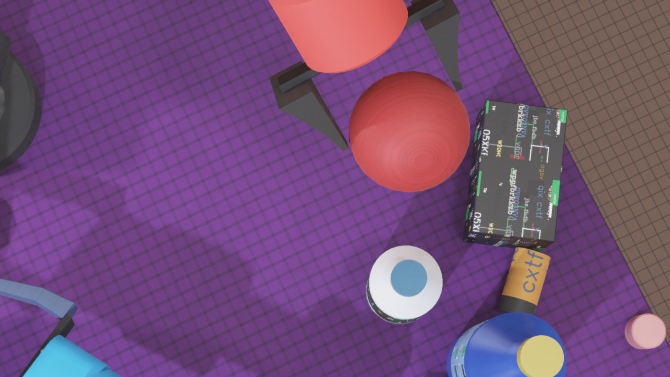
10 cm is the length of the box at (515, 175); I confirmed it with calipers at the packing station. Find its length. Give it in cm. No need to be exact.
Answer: 10 cm
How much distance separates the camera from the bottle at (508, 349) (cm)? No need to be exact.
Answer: about 73 cm
